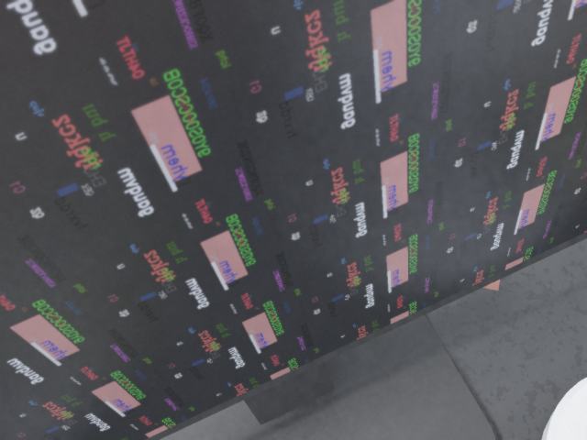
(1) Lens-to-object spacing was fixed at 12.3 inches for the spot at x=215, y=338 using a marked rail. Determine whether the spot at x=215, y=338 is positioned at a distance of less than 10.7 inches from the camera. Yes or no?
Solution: no
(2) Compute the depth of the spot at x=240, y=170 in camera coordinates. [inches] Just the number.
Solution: 8.9
